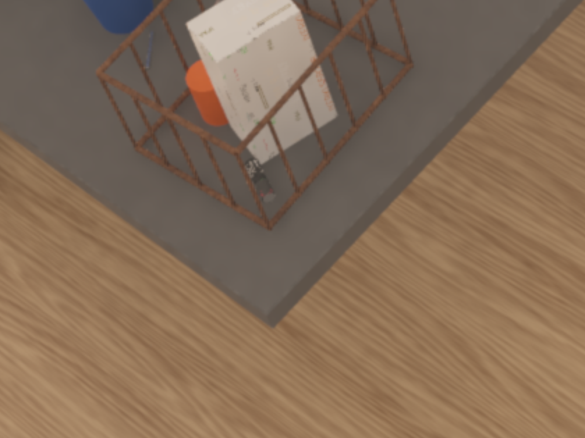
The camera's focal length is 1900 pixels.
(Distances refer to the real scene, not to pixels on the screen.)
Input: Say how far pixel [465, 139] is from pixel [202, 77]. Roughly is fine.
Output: Approximately 79 centimeters.
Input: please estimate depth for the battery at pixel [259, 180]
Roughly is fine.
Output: Somewhere near 190 centimeters.
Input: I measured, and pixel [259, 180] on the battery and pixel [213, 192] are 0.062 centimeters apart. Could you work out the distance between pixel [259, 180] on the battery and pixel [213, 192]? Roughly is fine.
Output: 0.062 centimeters can't be right. It looks like about 5 centimeters.
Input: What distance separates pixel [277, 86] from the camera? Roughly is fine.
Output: Close to 186 centimeters.
